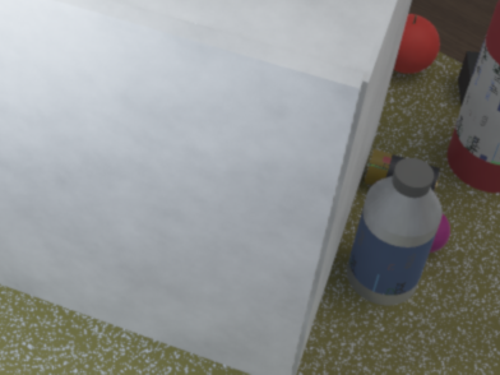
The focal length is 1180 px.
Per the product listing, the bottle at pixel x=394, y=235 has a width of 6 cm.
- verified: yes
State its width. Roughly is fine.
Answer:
6 cm
